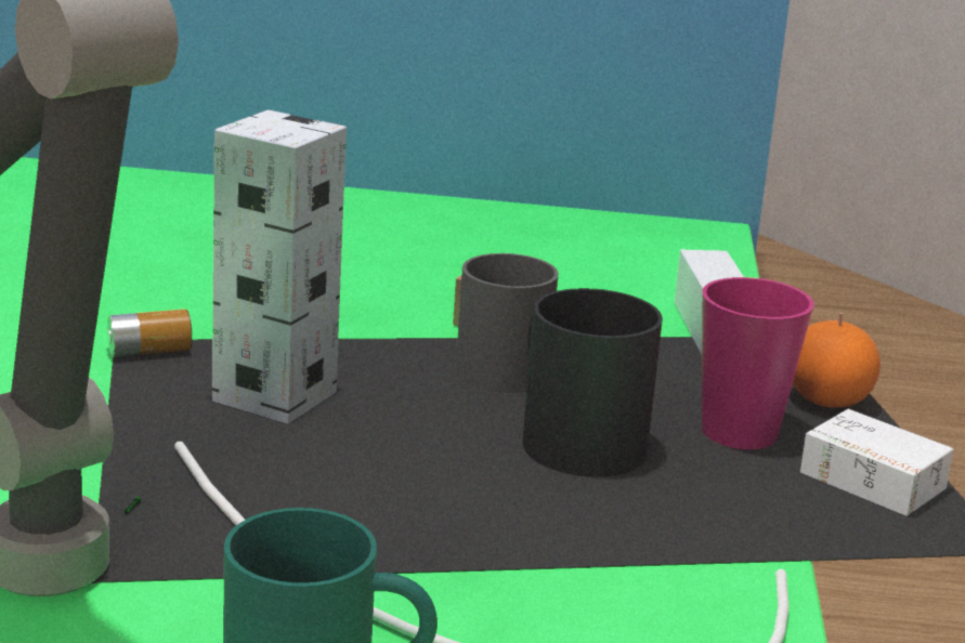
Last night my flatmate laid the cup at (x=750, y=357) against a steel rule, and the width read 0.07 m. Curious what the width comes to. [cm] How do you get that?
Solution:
Real span = 7.0 cm, as given
Answer: 7.0 cm
